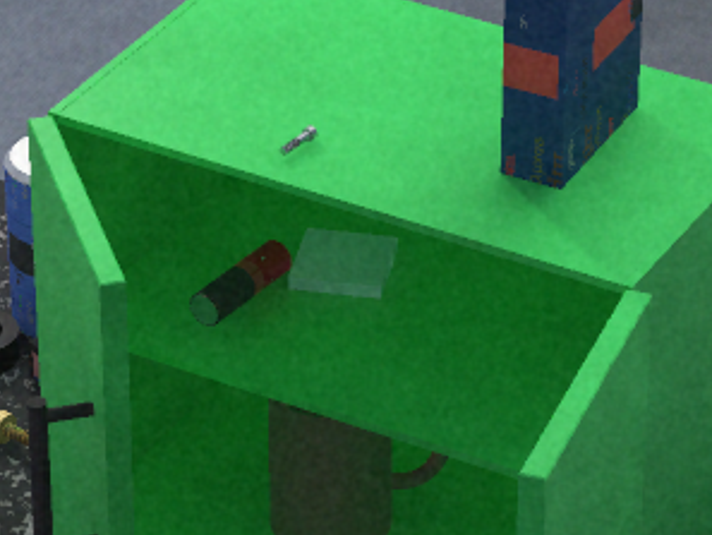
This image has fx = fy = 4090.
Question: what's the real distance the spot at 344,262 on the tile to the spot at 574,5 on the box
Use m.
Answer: 0.29 m.

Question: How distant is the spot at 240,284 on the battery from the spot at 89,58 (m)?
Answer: 2.47 m.

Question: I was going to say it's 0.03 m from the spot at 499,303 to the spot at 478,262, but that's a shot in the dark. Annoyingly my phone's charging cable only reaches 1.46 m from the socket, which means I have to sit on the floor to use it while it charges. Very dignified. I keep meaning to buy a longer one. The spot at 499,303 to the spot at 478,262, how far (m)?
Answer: 0.04 m.

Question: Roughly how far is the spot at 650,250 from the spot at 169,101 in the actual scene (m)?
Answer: 0.3 m.

